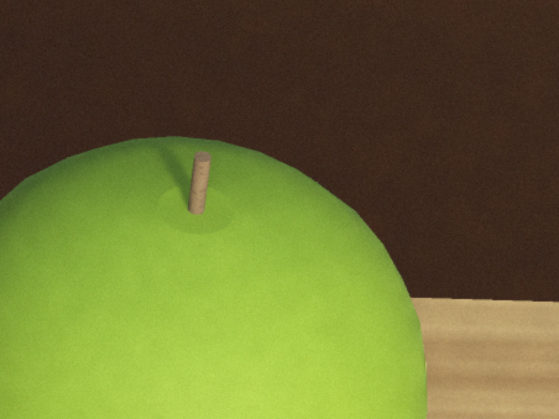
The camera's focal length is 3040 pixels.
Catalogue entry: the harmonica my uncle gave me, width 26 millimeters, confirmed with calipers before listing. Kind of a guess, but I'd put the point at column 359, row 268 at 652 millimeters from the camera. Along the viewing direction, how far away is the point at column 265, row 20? approx. 1892 millimeters
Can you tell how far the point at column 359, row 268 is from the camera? approx. 460 millimeters
